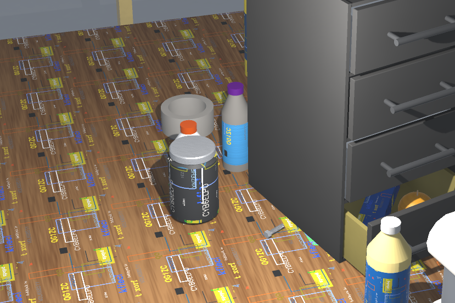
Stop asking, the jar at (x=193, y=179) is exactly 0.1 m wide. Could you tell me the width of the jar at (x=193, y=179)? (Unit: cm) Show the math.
Actual size ≈ 10.0 cm, as given
There's nothing to calculate: the width is 10.0 cm.
